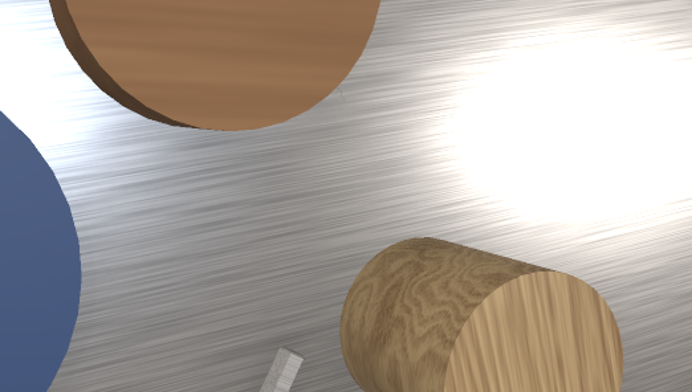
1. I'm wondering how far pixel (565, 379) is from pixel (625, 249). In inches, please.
Around 2.9 inches, point to point.
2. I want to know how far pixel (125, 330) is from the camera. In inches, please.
About 6.7 inches.
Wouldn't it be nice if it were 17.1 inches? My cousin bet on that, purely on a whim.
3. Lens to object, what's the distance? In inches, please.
6.7 inches or so.
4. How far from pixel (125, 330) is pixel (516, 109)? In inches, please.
About 4.3 inches.
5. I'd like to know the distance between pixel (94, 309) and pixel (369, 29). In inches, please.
My estimate is 3.2 inches.
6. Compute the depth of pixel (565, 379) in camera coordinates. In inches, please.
I'd say 6.5 inches.
